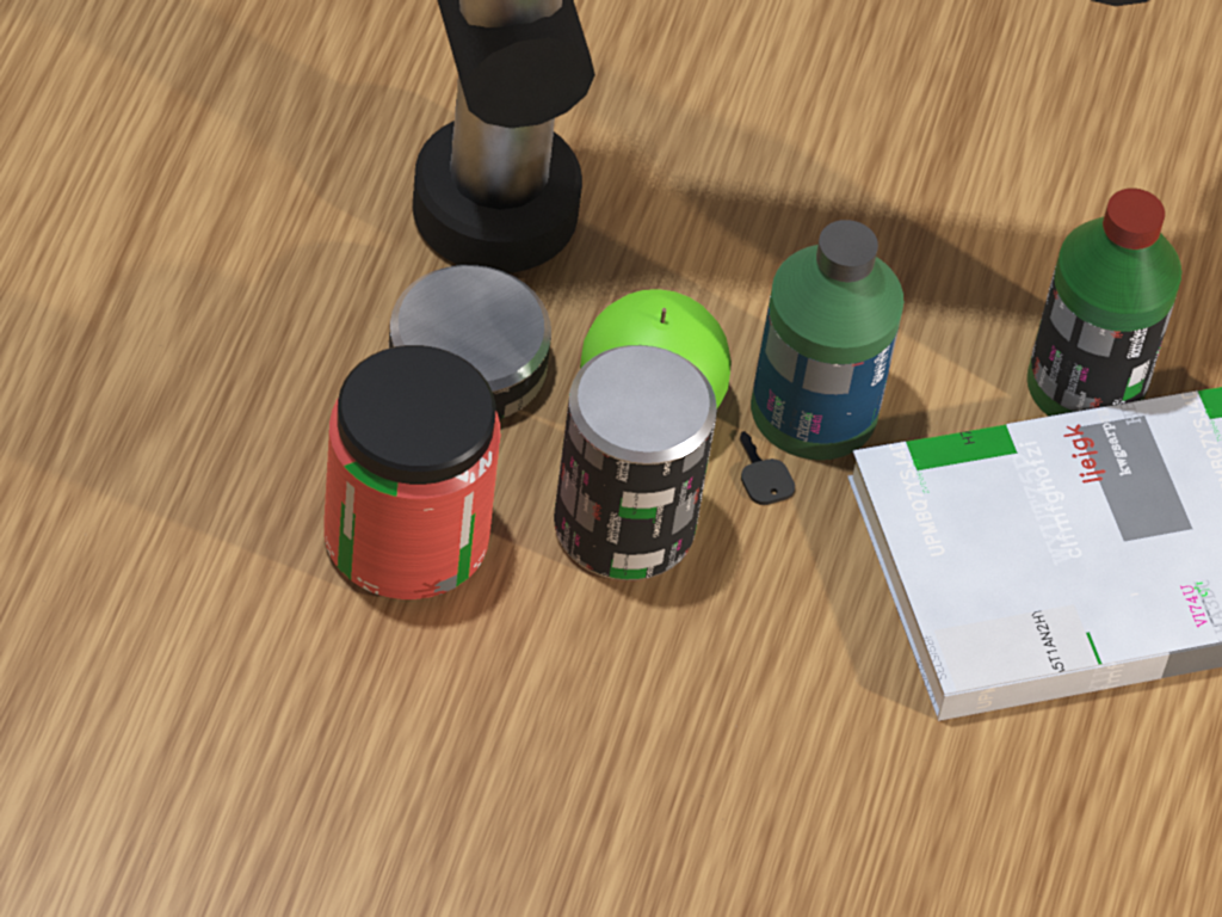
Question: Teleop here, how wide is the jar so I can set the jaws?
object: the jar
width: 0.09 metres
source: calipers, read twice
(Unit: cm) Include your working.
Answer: Real size = 9.0 cm (your figure)
Answer: 9.0 cm
